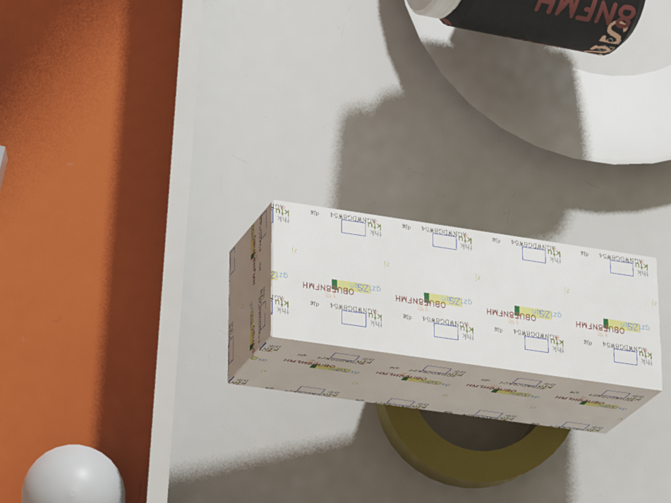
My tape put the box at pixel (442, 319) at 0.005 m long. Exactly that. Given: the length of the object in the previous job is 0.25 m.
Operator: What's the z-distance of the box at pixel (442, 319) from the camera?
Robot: about 1.56 m
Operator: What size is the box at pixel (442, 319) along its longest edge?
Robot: About 0.23 m, going by the photo. Is 0.005 m a typo?
